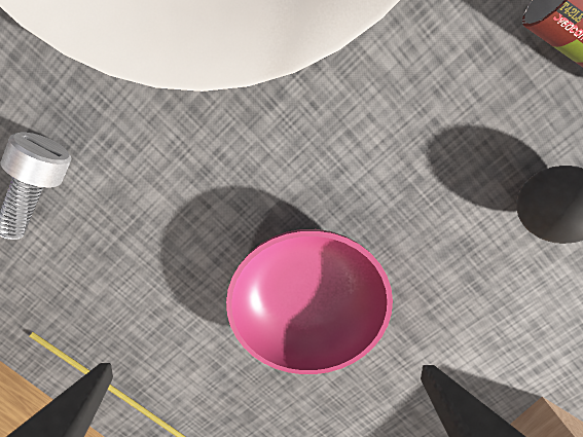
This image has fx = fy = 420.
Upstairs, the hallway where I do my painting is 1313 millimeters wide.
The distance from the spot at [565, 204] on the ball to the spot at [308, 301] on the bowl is 141 millimeters.
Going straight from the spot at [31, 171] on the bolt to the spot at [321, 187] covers 152 millimeters.
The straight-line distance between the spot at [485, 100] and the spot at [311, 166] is 96 millimeters.
